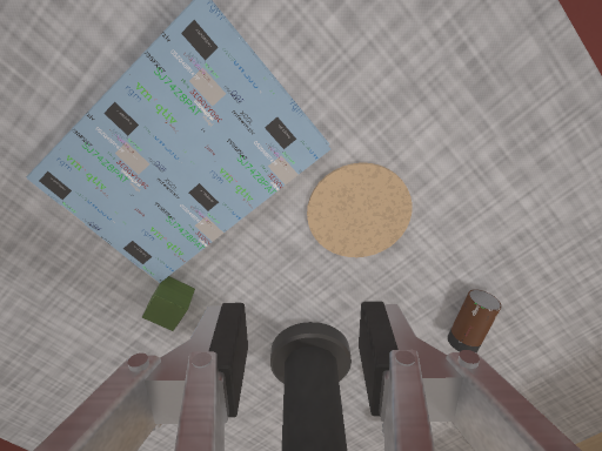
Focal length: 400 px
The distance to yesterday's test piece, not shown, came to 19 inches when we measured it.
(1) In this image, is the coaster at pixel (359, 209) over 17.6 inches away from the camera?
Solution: No
